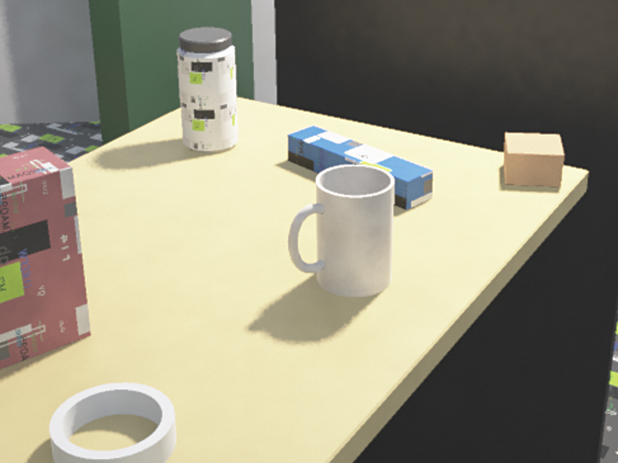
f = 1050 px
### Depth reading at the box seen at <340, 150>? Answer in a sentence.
I'd estimate 125.3 cm.

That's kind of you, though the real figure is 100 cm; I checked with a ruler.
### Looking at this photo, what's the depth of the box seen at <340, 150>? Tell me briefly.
100 cm, going by the figure you gave.

